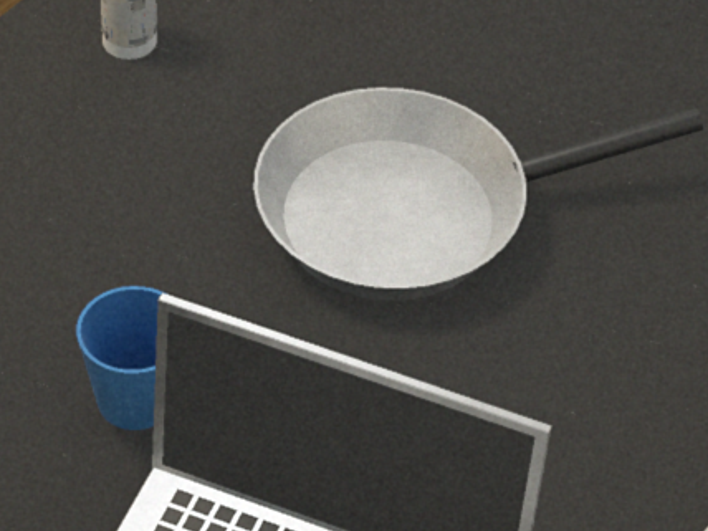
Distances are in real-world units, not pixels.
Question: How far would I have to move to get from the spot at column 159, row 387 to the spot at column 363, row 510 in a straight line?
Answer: ~19 cm

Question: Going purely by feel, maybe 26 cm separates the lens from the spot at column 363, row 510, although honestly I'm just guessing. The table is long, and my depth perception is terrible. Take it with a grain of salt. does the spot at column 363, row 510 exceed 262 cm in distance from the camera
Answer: no

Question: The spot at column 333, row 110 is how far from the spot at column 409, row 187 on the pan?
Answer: ~10 cm

